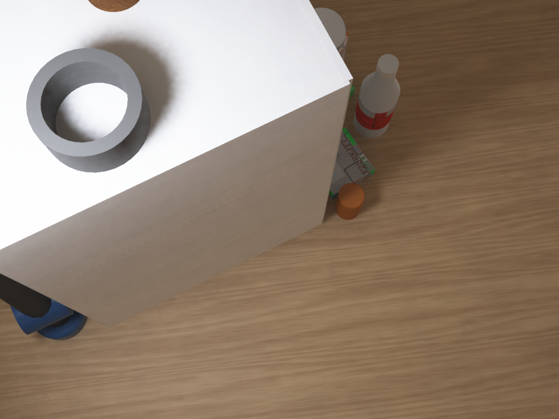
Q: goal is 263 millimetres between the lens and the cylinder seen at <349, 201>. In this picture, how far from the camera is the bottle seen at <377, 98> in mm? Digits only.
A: 1204
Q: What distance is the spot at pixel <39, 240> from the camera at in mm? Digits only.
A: 746
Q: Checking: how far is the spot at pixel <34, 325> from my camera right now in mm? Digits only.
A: 1150
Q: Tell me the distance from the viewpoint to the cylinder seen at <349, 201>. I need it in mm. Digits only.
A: 1245
